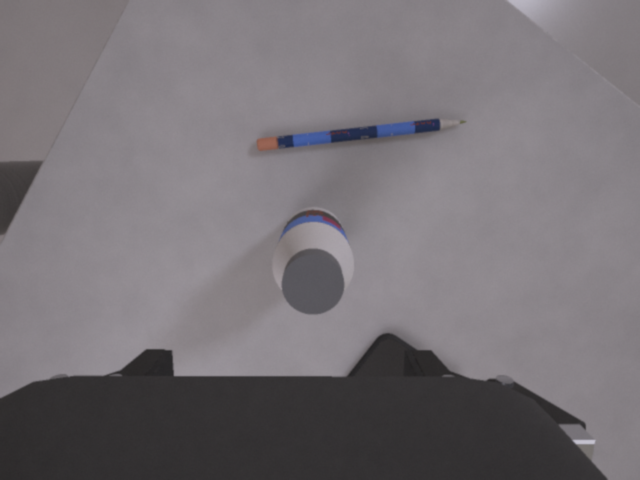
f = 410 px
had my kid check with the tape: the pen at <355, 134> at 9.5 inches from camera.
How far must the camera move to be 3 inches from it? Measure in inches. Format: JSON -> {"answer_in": 6.5}
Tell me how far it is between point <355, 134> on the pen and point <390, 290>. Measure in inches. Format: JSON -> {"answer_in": 4.1}
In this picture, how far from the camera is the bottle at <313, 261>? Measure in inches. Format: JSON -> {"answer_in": 6.5}
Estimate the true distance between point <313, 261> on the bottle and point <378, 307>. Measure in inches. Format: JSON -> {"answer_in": 4.7}
